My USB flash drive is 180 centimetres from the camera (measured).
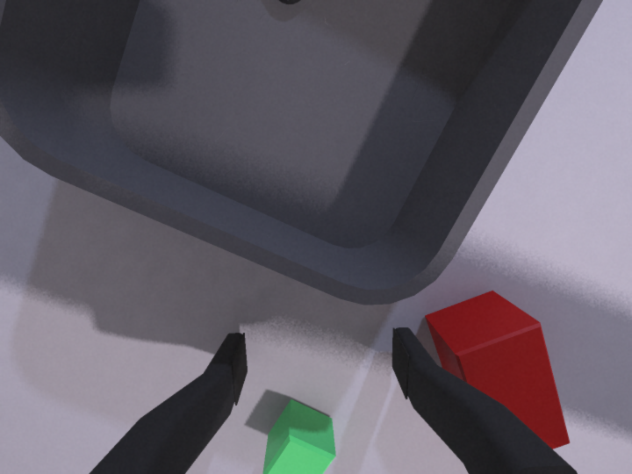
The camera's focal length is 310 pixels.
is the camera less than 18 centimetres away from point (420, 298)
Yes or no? yes
